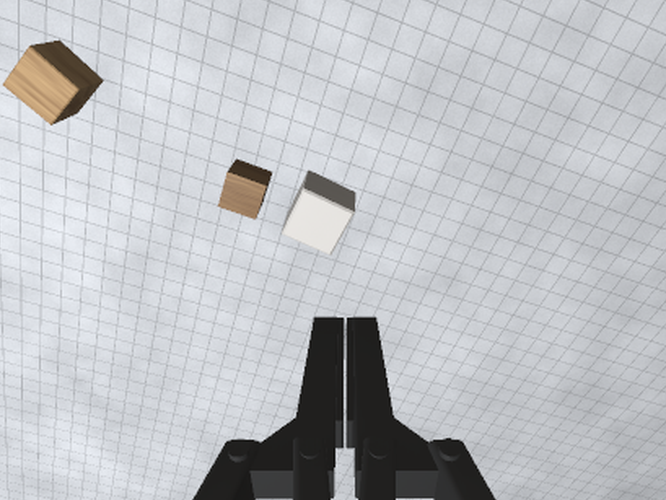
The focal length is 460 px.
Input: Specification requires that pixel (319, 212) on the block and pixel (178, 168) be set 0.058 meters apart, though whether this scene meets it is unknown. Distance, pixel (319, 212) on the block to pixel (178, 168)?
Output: 0.083 meters.
